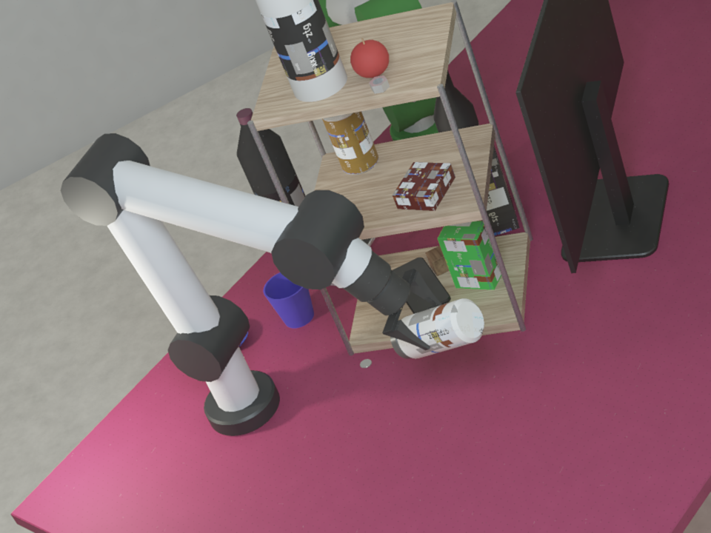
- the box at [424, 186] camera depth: 2.6m
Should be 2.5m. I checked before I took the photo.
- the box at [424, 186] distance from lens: 2.5m
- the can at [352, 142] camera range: 2.6m
